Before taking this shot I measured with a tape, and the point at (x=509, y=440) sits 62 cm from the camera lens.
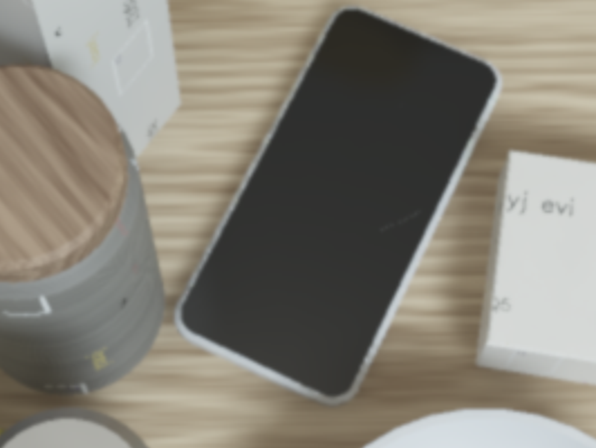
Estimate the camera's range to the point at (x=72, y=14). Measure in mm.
544 mm
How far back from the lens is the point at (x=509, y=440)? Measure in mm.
620 mm
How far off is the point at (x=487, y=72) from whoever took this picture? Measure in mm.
710 mm
